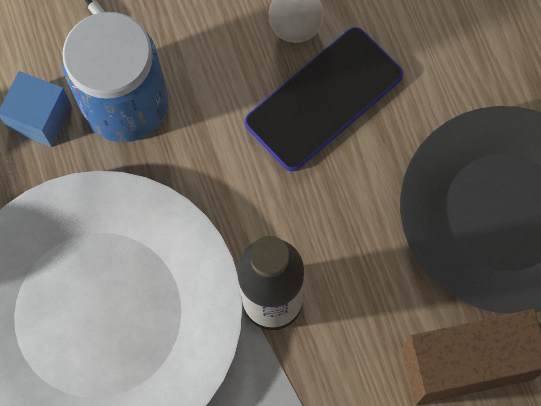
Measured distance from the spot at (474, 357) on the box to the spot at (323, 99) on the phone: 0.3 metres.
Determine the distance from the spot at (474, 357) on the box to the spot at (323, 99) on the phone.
0.3 metres
